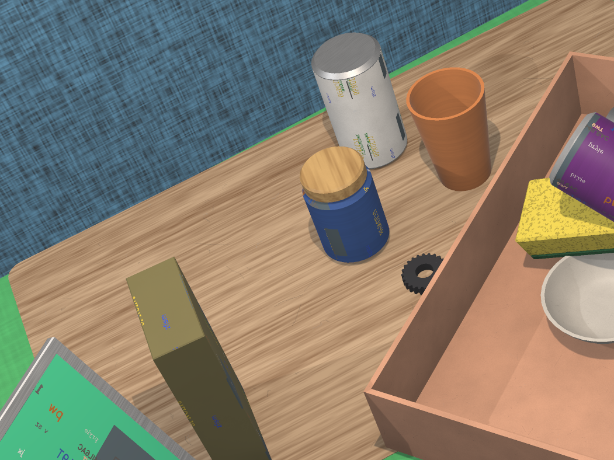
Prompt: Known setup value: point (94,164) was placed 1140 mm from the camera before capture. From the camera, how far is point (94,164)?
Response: That's 1140 mm.

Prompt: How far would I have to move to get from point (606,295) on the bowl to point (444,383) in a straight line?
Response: 116 mm

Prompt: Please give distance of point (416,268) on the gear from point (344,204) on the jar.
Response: Straight line: 67 mm.

